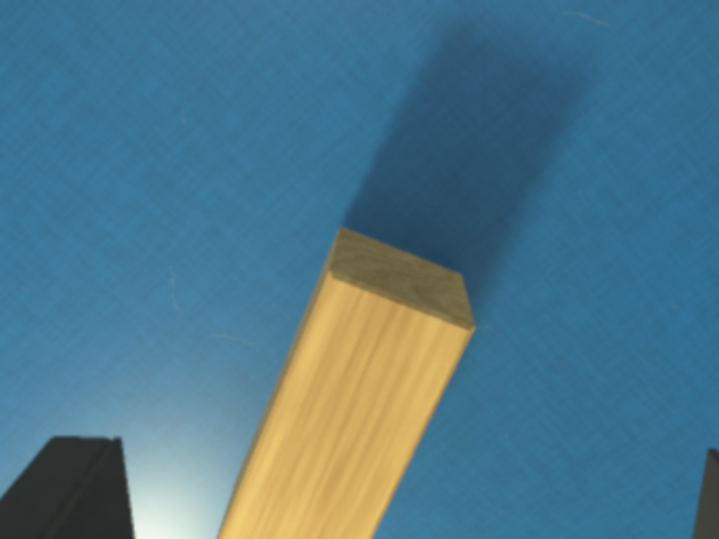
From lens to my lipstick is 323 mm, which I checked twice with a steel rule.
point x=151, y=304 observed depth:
266 mm
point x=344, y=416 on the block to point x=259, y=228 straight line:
72 mm
